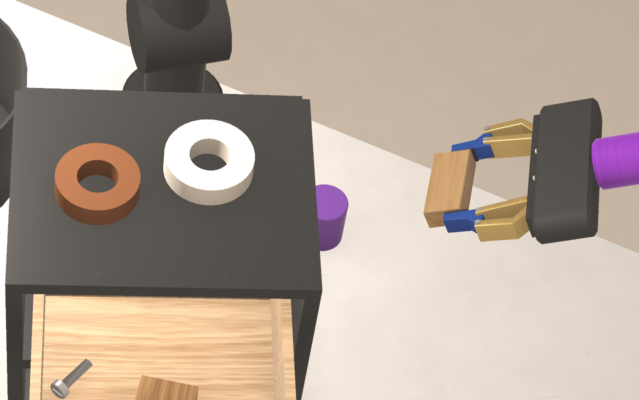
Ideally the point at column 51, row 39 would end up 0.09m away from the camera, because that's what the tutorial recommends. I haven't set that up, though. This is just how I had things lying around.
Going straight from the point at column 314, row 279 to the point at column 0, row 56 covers 0.45m.
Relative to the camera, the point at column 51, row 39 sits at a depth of 1.94m.
